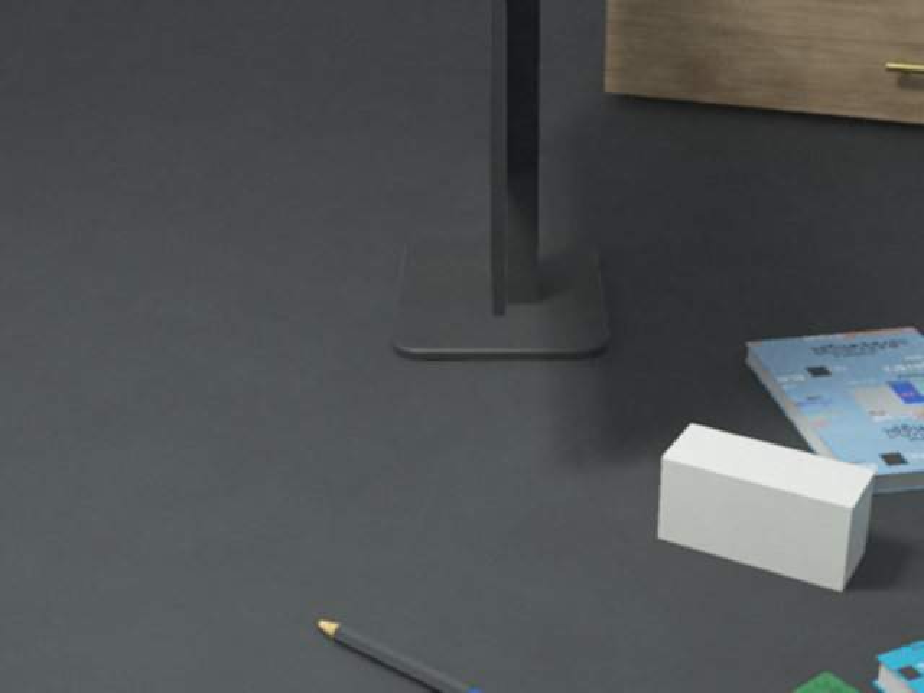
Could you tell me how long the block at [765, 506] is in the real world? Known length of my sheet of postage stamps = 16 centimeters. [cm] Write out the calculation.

Depth ≈ 83.8 cm
Endpoints: (661, 481), (866, 533)
Size in the image = √((866 - 661)² + (533 - 481)²) = 211 px
Focal length ≈ 1430 px
Actual size = depth · size in the image / focal length = 83.8 · 211 / 1430 = 12.4 cm
